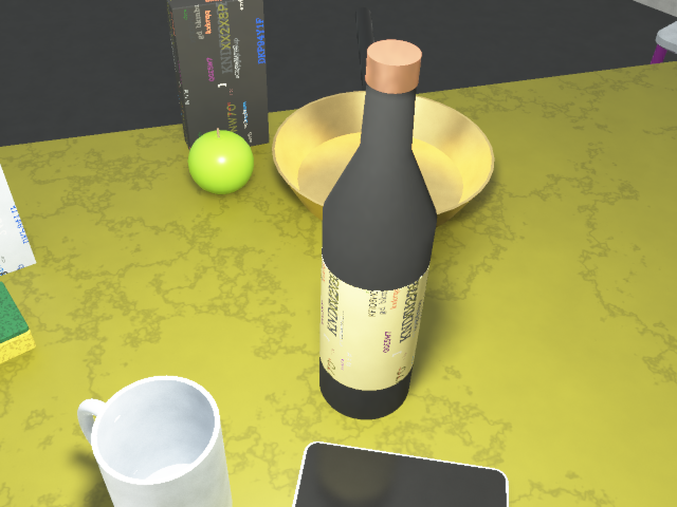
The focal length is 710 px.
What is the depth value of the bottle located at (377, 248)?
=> approximately 441 millimetres
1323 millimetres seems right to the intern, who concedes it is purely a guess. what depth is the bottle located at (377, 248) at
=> approximately 441 millimetres
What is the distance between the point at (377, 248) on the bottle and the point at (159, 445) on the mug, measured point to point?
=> approximately 218 millimetres
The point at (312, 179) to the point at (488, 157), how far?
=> approximately 194 millimetres
